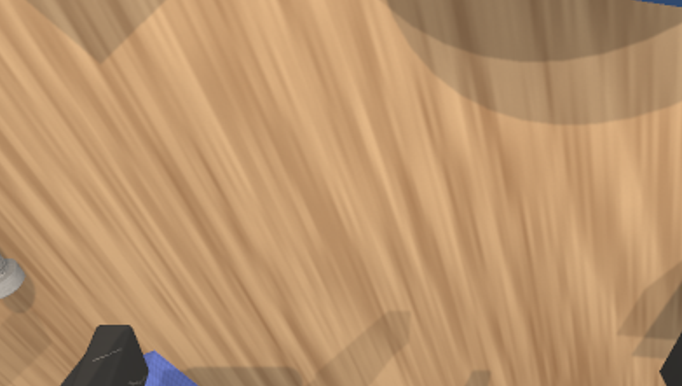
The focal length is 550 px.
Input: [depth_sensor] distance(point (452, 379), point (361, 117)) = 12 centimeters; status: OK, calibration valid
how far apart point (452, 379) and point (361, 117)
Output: 12 centimeters
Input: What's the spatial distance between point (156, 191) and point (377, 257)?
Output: 7 centimeters
